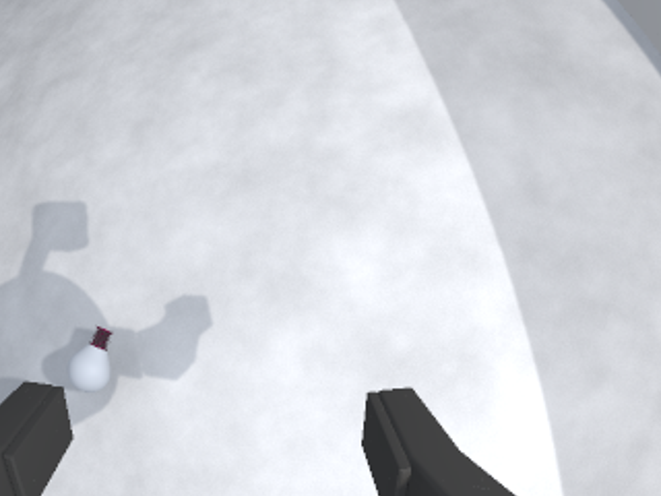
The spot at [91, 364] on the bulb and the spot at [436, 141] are 24 cm apart.
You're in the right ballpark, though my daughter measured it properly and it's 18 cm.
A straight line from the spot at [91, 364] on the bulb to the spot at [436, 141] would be 18 cm long.
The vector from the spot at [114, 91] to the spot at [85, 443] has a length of 21 cm.
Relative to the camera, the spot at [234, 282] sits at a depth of 20 cm.
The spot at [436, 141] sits 21 cm from the camera.
